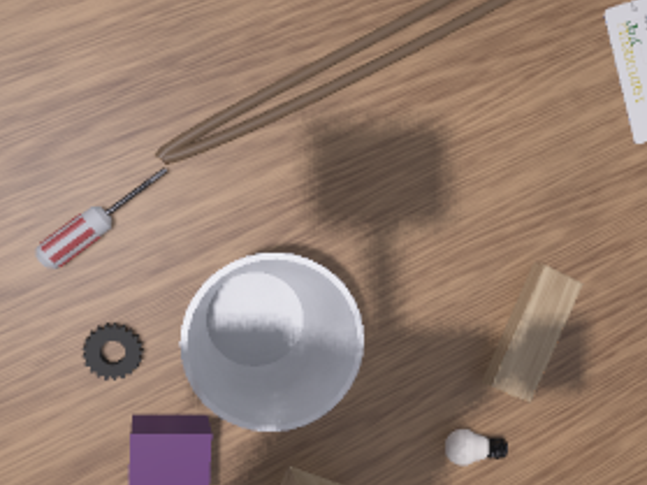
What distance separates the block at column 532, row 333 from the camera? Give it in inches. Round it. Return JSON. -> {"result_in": 18}
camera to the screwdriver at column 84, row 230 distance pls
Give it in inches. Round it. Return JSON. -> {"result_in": 16}
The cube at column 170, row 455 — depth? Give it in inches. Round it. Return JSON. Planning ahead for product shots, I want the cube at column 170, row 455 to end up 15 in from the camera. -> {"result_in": 16}
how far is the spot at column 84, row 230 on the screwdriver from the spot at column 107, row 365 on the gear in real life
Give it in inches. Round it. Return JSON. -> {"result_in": 3}
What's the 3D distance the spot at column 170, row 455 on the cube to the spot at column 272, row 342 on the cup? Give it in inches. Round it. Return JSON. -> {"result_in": 3}
